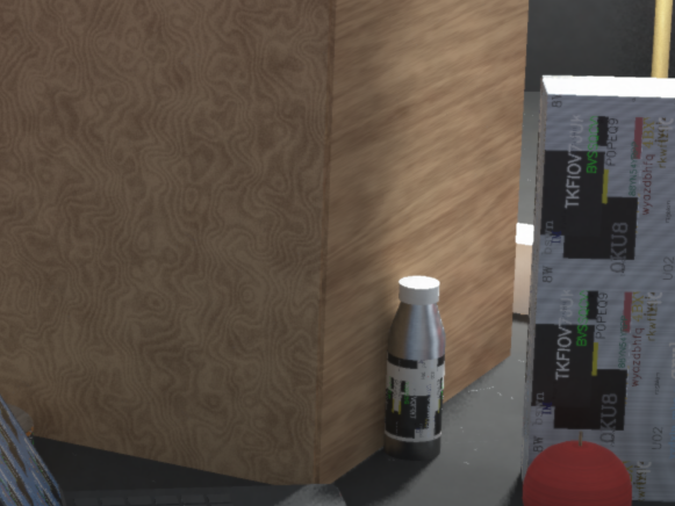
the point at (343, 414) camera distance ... 7.9 feet
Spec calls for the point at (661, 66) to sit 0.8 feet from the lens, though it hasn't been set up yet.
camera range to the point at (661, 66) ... 10.5 feet
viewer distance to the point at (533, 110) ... 11.5 feet
